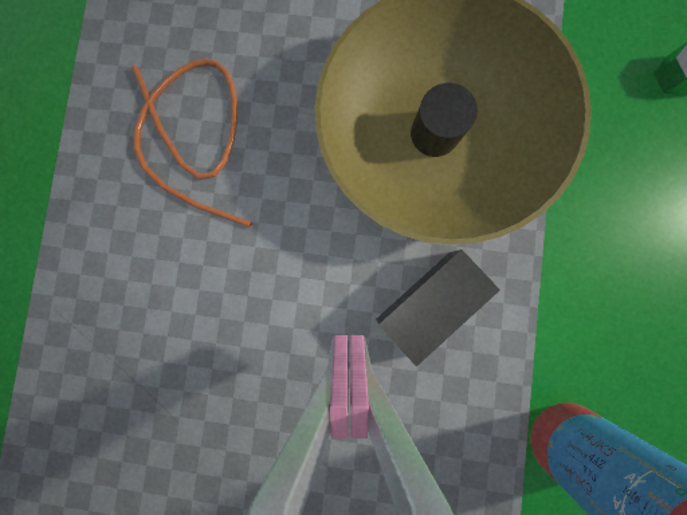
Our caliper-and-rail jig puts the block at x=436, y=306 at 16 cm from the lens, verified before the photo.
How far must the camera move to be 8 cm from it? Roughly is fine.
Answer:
8 cm
